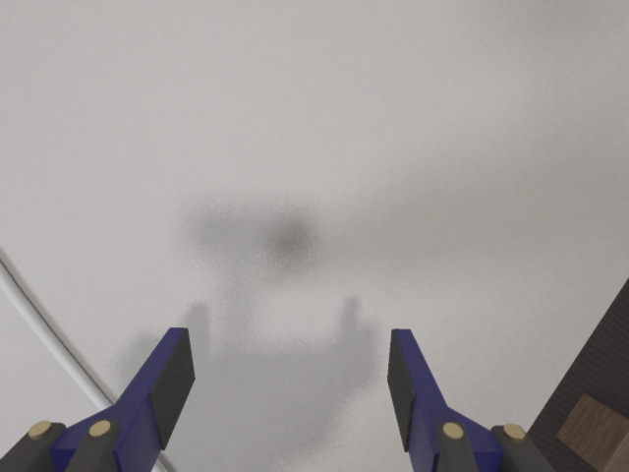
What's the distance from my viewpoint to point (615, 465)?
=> approx. 146.8 centimeters
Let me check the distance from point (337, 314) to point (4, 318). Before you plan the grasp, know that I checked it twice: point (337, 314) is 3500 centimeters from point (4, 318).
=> It looks closer to 16.1 centimeters, so I'd double-check that 3500 centimeters.
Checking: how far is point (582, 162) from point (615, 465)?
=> approx. 186.8 centimeters
